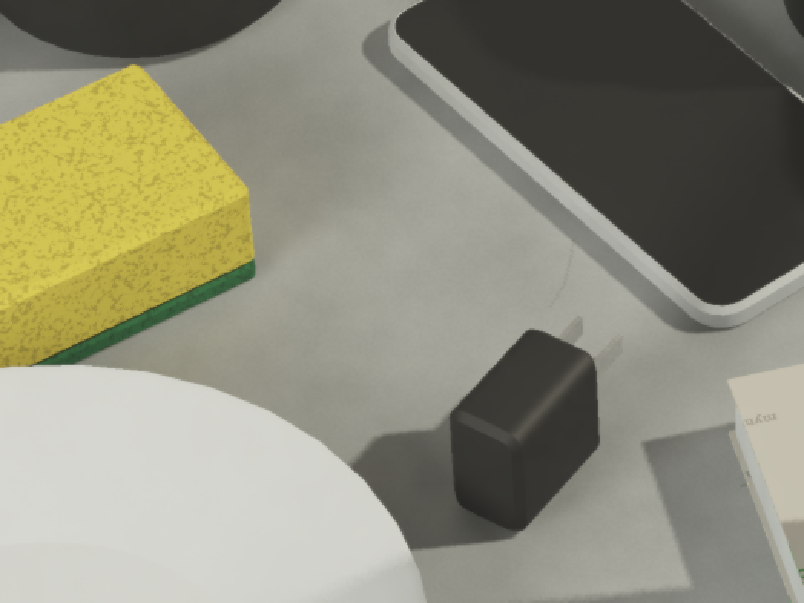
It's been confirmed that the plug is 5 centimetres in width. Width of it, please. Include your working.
Physical size ≈ 5.0 cm (your figure)
There's nothing to calculate: the width is 5.0 cm.
